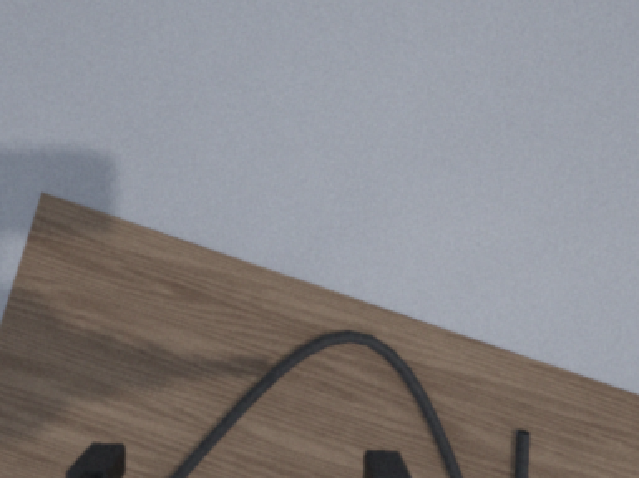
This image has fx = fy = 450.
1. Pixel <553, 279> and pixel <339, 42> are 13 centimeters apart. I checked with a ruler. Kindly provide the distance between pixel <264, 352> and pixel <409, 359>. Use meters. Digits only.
0.059
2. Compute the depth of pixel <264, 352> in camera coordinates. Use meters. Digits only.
0.181
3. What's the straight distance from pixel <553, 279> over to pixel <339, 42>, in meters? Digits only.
0.13
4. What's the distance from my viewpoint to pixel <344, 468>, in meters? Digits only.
0.184
